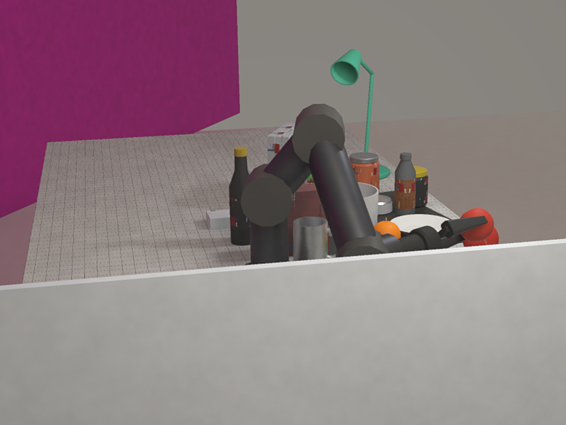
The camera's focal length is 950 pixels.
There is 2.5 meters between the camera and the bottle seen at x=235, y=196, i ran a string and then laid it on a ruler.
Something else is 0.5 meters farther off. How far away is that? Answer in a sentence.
That comes to 3 meters.
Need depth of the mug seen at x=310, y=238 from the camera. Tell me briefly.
Depth: 2.3 meters.
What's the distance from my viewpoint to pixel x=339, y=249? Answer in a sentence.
The camera is 2 meters from pixel x=339, y=249.
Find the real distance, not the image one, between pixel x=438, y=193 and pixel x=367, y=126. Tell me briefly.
2.7 meters
